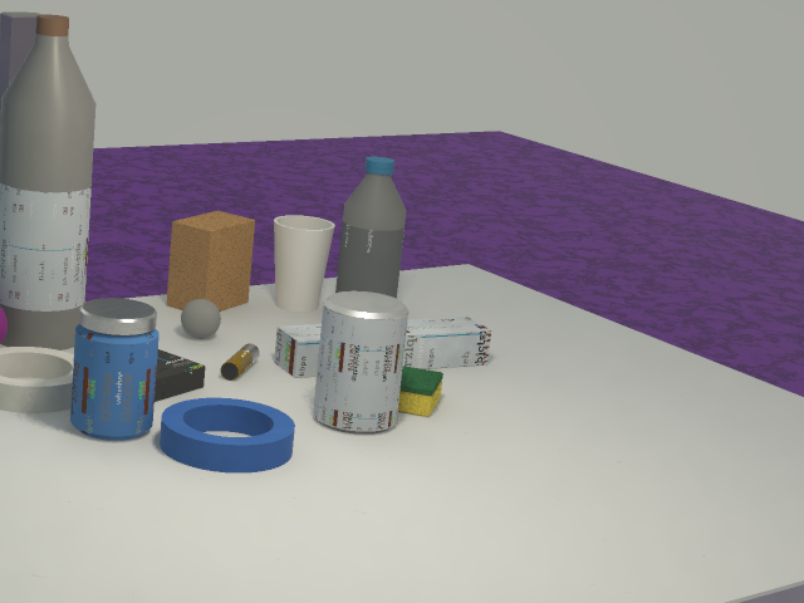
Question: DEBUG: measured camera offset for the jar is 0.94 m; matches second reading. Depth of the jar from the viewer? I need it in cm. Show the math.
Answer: Depth = 94.0 cm, as given
So the depth is 94.0 cm.
